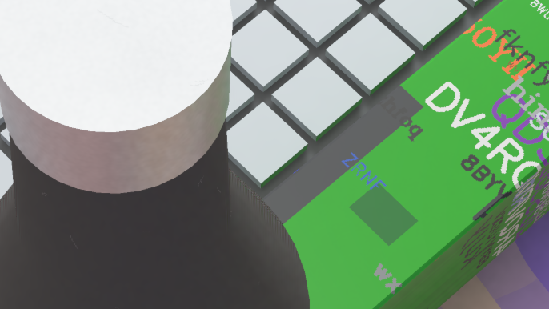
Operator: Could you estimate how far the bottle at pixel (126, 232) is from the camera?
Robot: approx. 24.7cm
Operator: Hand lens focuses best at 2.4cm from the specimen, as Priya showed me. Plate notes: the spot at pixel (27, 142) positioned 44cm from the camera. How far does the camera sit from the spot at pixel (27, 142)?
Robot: 44cm
